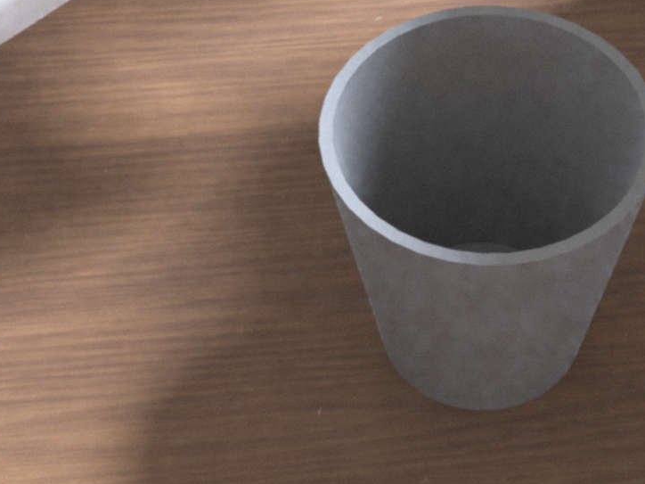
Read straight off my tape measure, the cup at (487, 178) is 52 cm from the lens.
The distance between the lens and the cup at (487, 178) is 52 cm.
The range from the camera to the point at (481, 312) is 44 cm.
